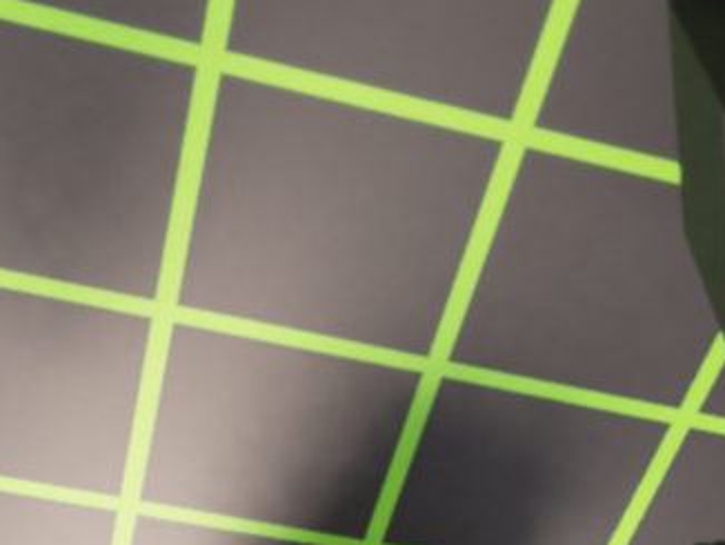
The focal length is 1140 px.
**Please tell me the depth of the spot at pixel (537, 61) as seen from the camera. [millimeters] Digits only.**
119

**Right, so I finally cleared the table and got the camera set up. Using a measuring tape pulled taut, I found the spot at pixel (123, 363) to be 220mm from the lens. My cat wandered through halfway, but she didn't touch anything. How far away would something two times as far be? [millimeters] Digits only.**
440

